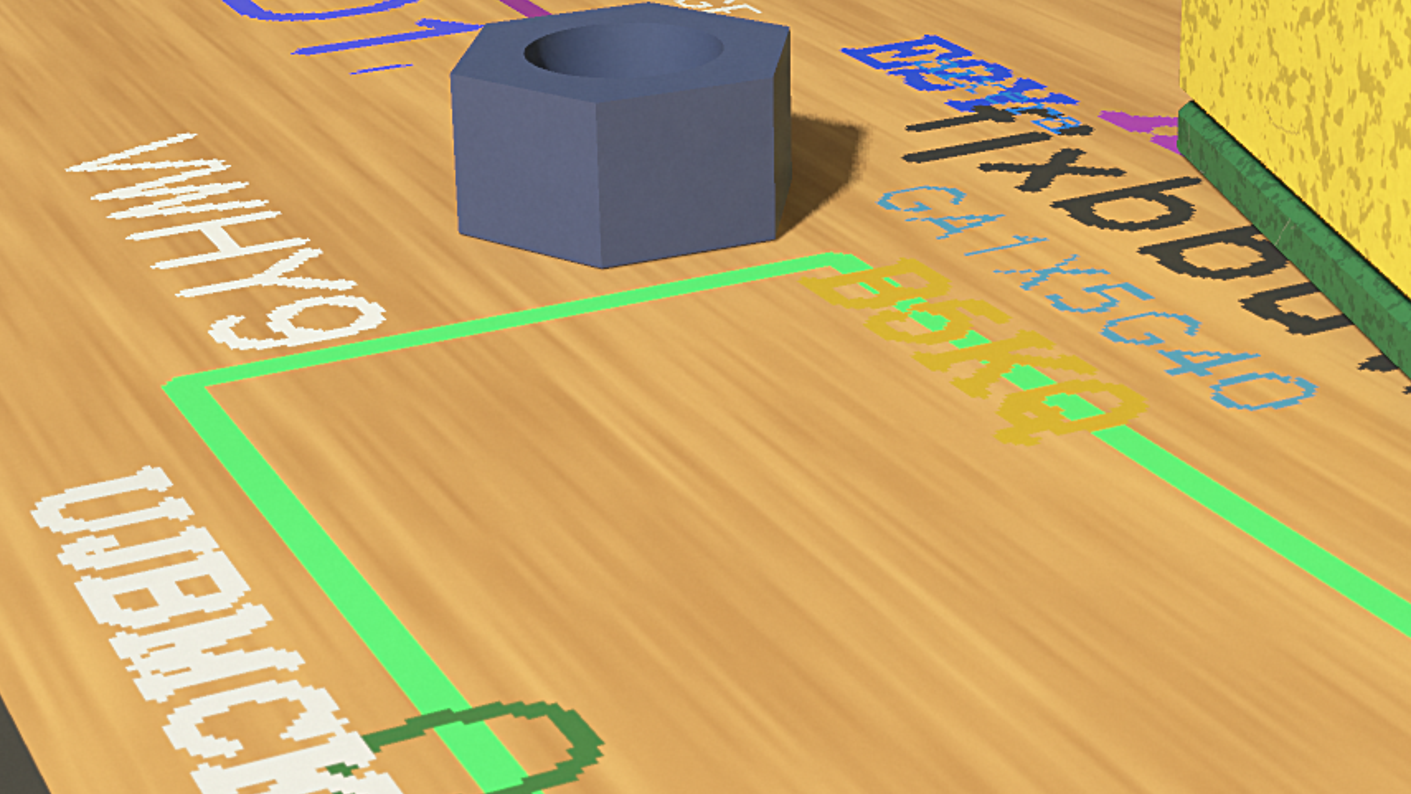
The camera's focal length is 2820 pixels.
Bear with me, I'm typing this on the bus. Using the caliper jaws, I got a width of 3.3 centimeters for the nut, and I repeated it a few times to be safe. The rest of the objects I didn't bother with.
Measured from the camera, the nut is 26.7 centimeters away.
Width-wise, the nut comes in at 3.3 centimeters.
